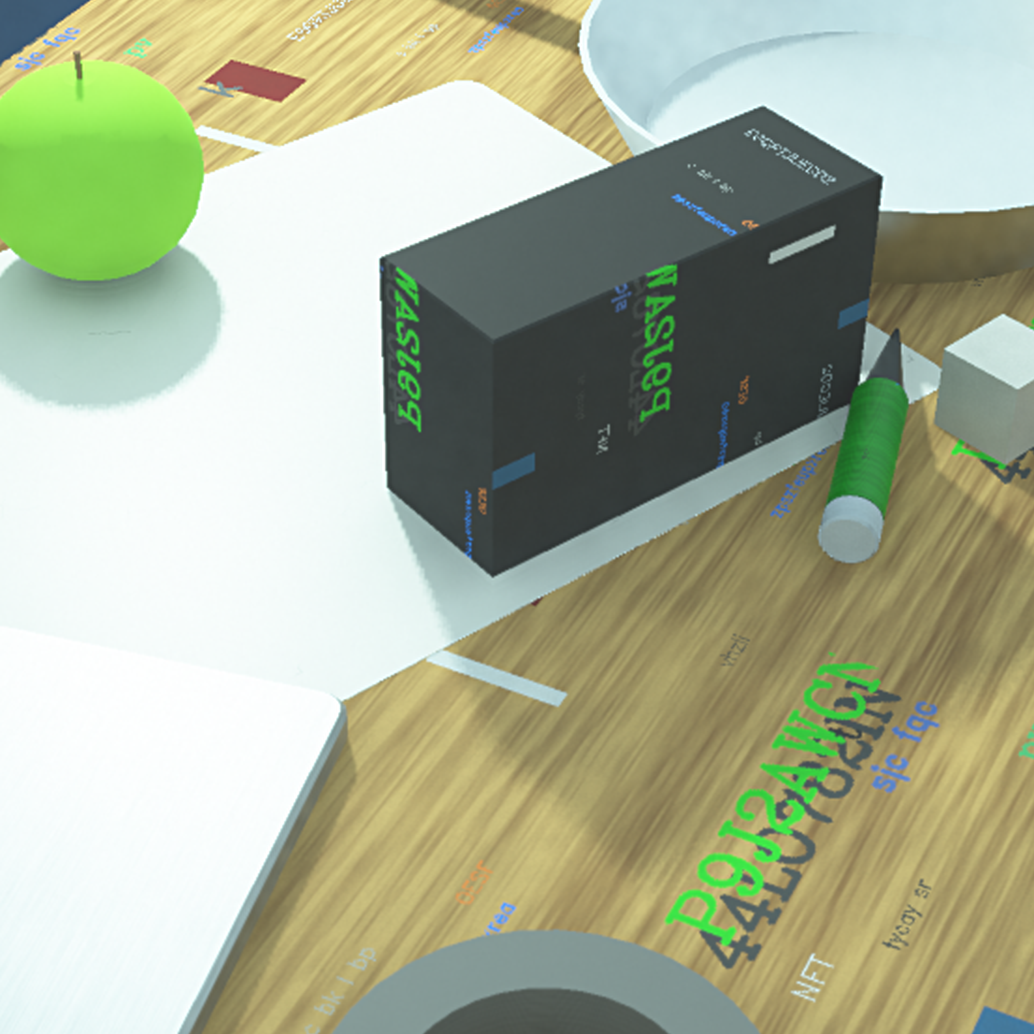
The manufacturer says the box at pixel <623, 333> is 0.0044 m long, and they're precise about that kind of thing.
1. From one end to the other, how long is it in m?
That 0.0044 m doesn't fit this picture. I'd estimate 0.17 m.
